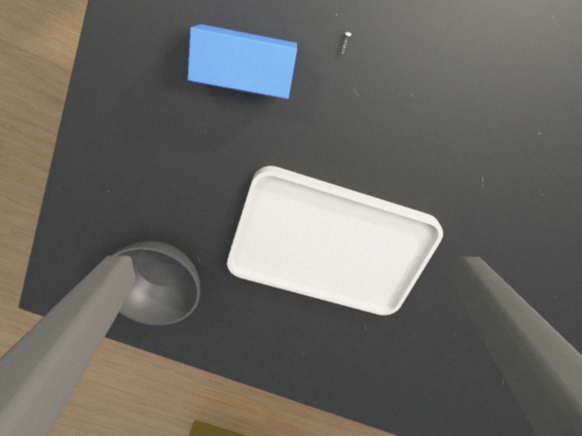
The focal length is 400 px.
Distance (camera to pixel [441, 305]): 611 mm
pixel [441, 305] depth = 611 mm.
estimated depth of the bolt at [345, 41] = 428 mm.
